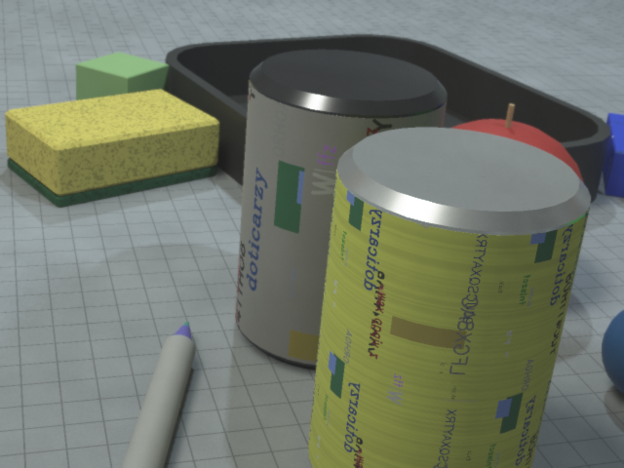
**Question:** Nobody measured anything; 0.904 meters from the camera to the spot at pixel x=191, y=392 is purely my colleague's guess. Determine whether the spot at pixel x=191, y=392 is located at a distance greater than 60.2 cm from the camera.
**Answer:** No.

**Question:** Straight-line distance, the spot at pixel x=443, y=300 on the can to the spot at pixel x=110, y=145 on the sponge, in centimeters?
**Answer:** 28.1

